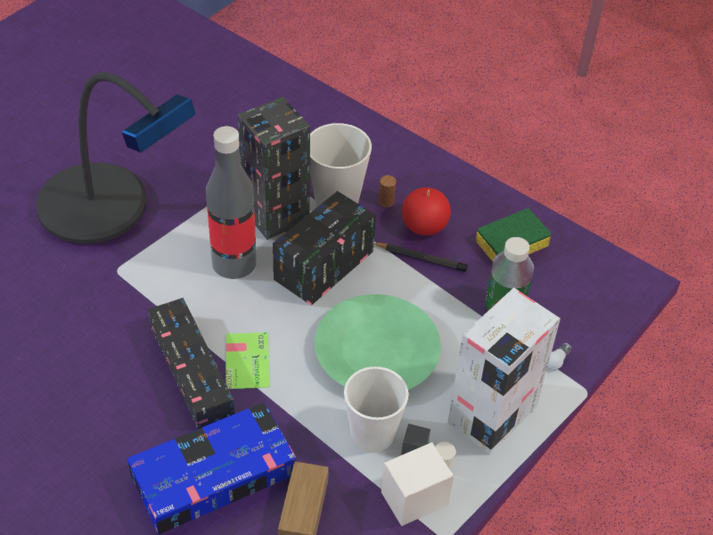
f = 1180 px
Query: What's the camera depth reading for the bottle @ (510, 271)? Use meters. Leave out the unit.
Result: 1.47
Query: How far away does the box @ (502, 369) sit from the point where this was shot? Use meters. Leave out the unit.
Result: 1.28
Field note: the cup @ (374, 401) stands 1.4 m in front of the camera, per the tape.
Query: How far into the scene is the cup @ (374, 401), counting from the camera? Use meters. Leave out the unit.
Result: 1.4
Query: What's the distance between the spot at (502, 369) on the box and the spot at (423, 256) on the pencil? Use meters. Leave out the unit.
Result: 0.34
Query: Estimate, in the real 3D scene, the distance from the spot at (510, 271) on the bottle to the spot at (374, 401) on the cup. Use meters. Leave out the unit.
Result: 0.23
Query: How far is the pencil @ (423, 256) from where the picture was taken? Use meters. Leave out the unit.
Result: 1.58
